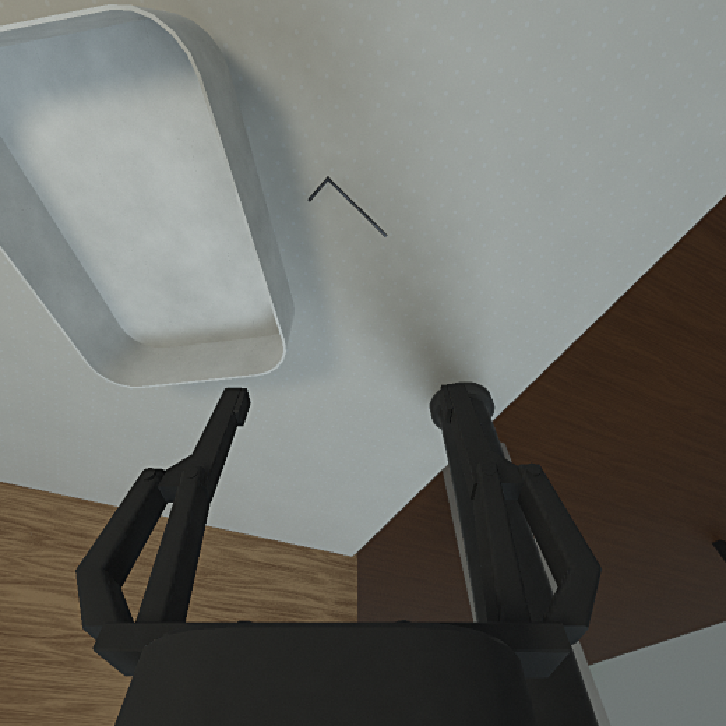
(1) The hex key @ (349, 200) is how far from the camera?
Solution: 0.377 m.
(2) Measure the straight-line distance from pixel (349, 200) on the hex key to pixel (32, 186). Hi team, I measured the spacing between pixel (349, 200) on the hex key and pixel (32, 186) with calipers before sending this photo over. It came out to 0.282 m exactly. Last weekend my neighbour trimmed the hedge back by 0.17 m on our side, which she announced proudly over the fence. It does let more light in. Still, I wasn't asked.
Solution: 0.282 m.
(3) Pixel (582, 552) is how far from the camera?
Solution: 0.101 m.
